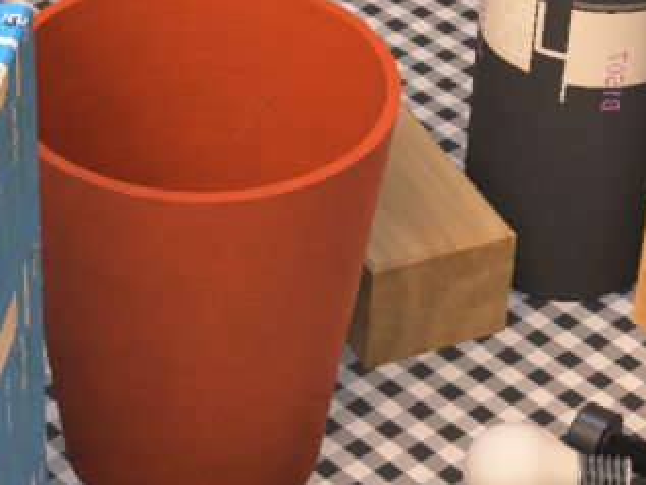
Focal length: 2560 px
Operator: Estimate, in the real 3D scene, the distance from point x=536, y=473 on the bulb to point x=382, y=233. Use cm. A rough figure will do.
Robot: The distance is about 8 centimeters.
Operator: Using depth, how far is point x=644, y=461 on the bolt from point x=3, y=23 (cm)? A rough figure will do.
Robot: I'd say 22 centimeters.
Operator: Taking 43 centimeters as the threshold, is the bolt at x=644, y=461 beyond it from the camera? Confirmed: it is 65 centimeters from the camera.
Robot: Yes
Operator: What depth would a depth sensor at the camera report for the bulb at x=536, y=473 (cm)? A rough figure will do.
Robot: Depth: 63 centimeters.
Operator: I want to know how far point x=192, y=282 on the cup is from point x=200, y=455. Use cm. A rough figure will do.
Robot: It comes to 6 centimeters.
